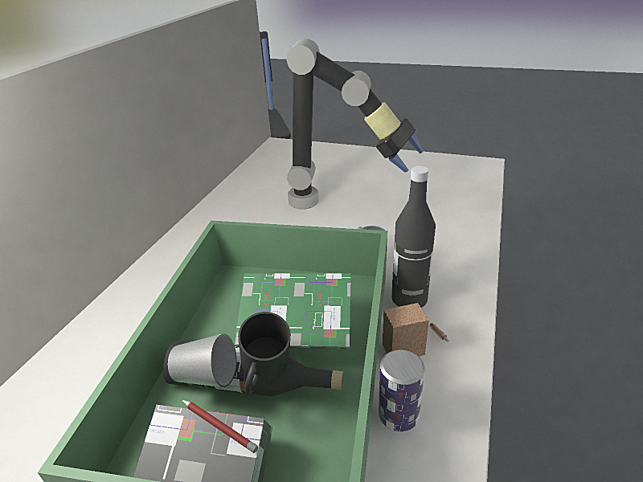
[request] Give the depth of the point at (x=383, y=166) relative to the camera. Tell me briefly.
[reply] I'd say 154.1 cm.
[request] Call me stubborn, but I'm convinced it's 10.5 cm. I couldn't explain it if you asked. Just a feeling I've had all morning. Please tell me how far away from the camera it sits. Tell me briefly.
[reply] About 154.1 cm.
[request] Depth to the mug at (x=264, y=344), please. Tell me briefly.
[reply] 79.1 cm.
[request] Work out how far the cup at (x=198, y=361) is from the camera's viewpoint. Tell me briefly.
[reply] Approximately 71.6 cm.
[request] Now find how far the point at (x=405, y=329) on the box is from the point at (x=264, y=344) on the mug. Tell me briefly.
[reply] Around 24.6 cm.
